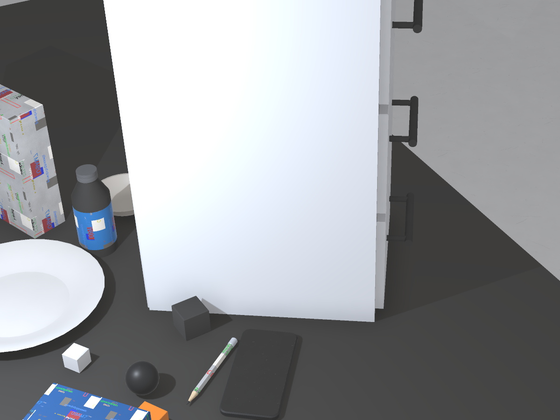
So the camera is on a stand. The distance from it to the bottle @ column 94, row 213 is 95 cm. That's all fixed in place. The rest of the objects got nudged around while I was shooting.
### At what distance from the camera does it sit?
95 cm

